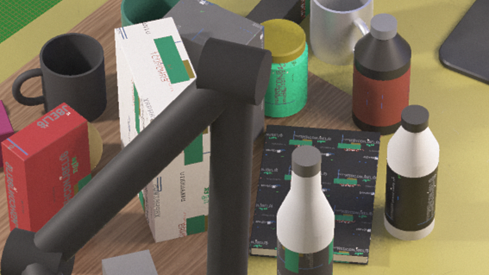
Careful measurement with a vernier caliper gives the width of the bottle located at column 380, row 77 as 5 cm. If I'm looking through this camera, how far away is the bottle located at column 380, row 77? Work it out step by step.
Real size ≈ 5.0 cm (your figure)
Opposite edges: (352, 72), (409, 75)
Apparent size = √((409 - 352)² + (75 - 72)²) = 57 px
Focal length ≈ 2630 px
Depth = focal length × real size / apparent size = 2630 × 5.0 / 57 = 230.7 cm
